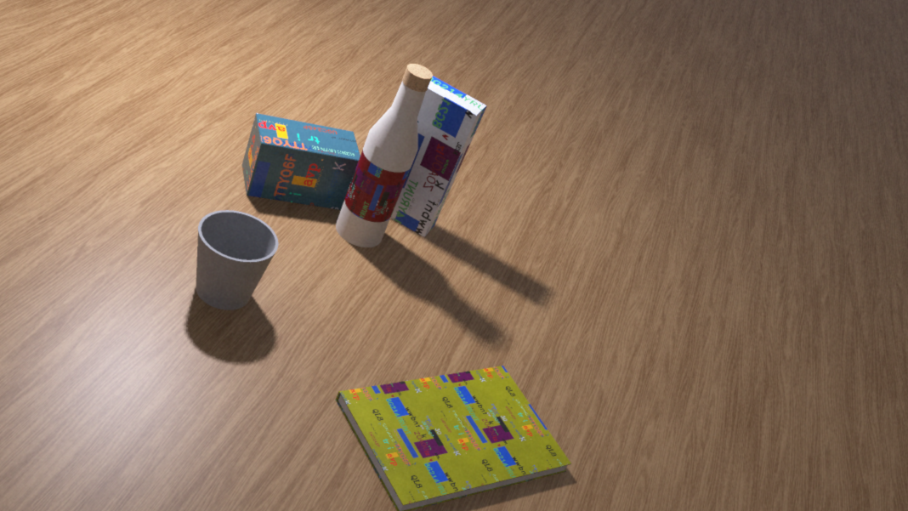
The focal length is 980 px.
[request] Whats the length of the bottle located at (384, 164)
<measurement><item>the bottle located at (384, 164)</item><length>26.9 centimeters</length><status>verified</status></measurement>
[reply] 26.9 centimeters
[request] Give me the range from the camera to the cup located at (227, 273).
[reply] 113.8 centimeters
